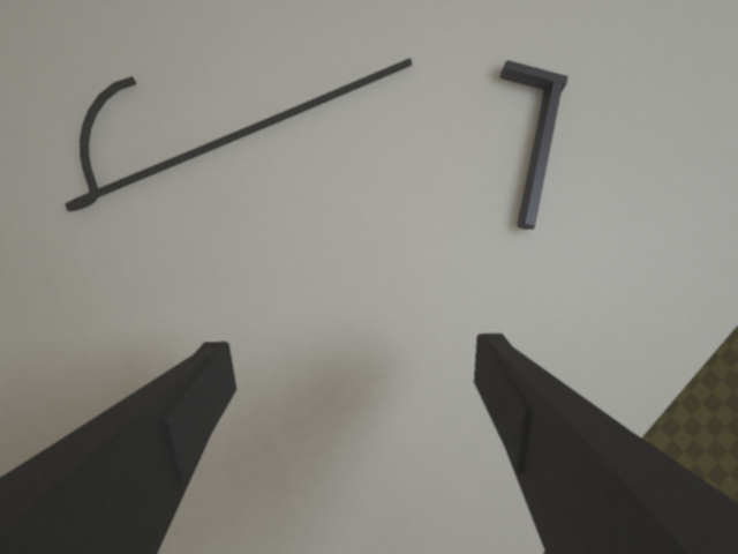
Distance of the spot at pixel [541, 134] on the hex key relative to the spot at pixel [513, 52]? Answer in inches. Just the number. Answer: 2
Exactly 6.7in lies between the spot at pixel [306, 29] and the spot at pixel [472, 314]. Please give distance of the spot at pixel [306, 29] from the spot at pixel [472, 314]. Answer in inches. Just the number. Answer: 6.7
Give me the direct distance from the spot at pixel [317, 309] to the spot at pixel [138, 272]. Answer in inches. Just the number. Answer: 3.4
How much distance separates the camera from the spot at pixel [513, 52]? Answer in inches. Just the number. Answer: 7.5
